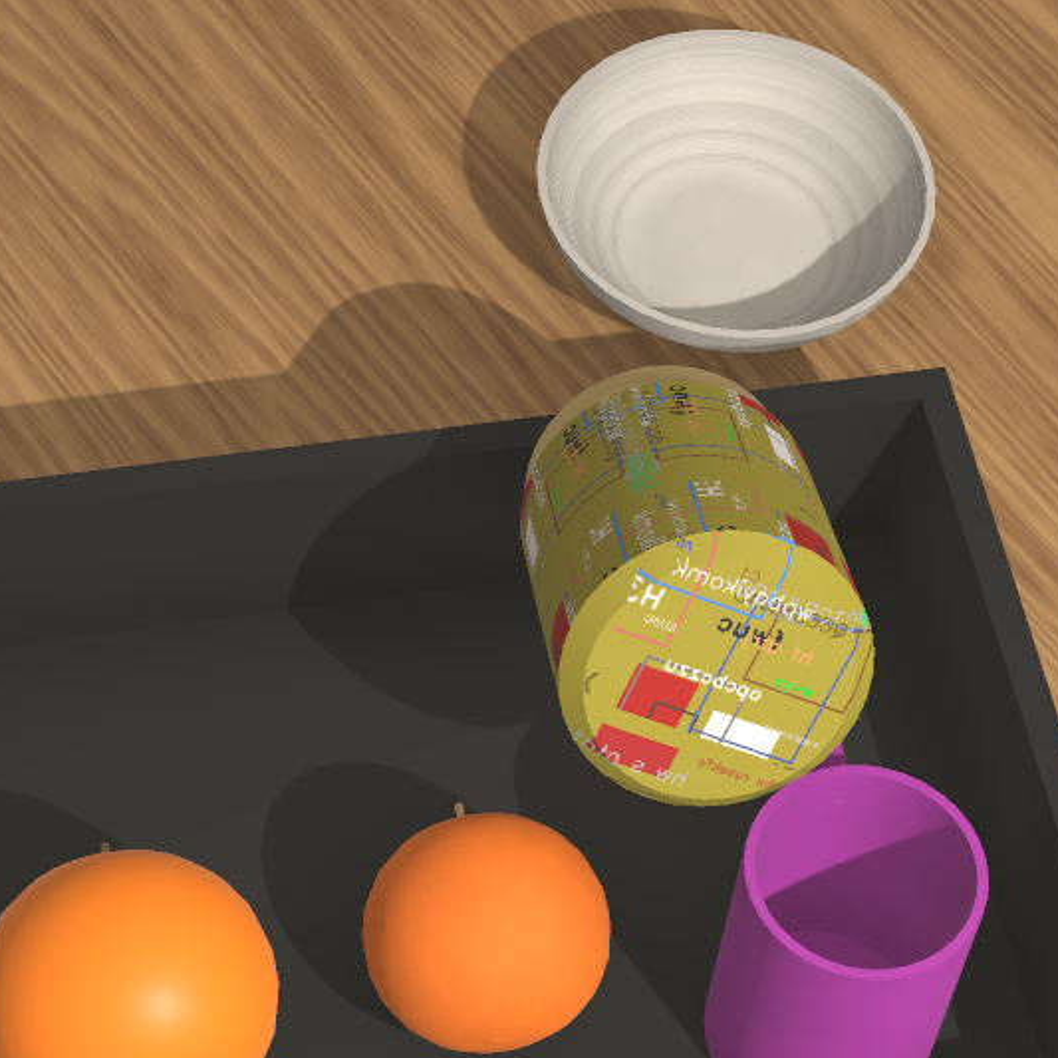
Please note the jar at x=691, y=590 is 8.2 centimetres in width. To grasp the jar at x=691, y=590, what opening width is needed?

No need to estimate: it's 8.2 centimetres.

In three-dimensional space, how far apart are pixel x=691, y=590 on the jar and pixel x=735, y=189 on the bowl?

It comes to 31 centimetres.

